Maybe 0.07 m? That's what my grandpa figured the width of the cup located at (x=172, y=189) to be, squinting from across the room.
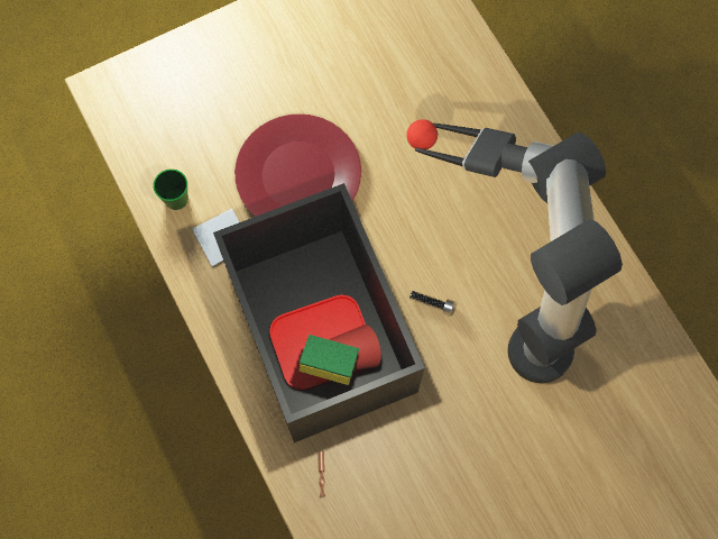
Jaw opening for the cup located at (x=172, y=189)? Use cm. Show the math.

Depth ≈ 215.7 cm
Edges: (159, 174), (187, 201)
Apparent size = √((187 − 159)² + (201 − 174)²) = 39 px
Focal length ≈ 1060 px
Real size = depth × apparent size / focal length = 215.7 × 39 / 1060 = 7.9 cm
